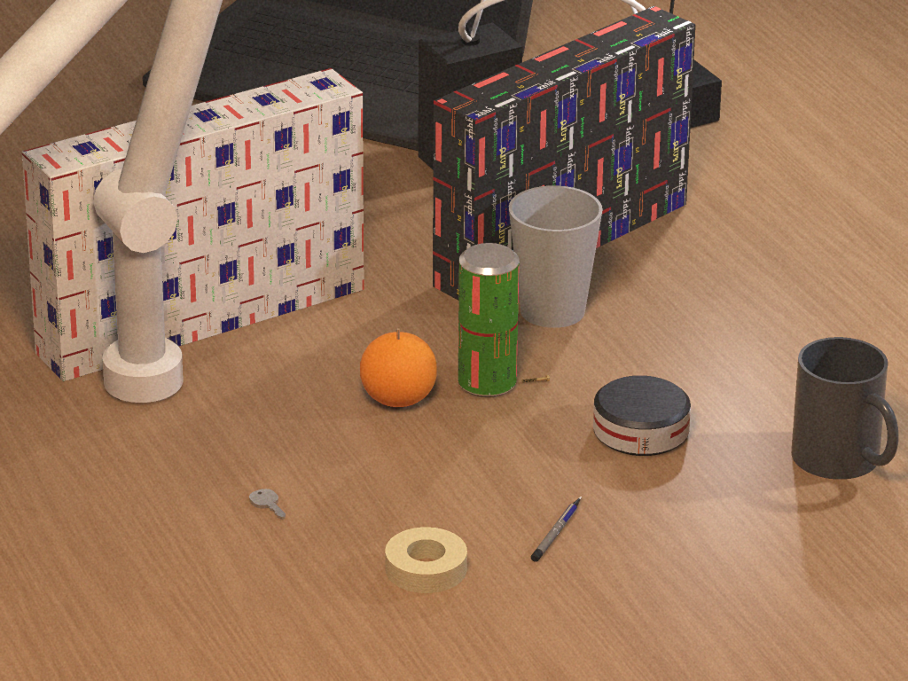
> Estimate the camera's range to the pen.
Roughly 9.1 feet.
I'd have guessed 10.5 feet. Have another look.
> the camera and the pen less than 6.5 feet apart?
No.
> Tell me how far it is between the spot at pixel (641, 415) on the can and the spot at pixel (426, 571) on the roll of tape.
About 0.9 feet.
